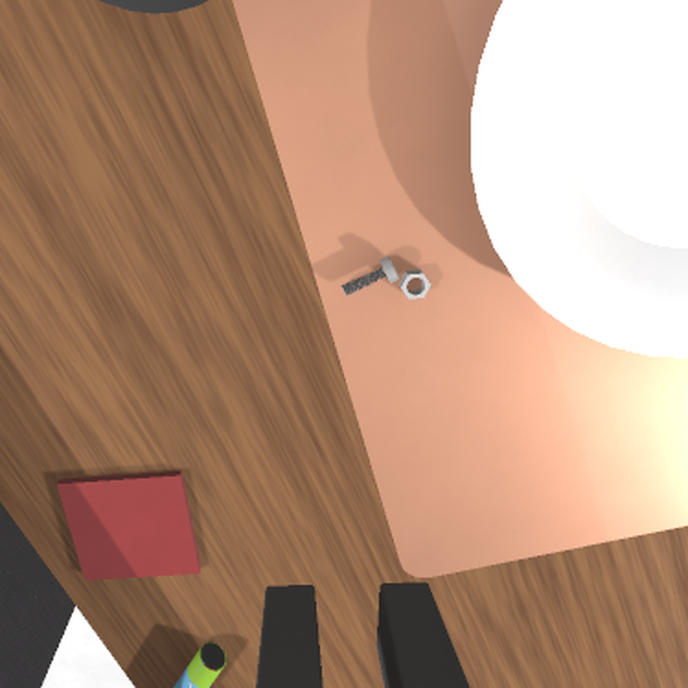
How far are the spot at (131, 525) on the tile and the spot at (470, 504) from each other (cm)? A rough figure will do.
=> 15cm
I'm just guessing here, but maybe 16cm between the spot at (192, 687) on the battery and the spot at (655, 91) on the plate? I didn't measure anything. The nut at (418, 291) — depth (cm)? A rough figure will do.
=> 23cm
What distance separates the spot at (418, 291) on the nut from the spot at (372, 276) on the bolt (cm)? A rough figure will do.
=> 2cm
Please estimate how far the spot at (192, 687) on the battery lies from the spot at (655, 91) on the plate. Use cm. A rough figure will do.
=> 32cm
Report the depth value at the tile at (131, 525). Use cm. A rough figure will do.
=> 26cm
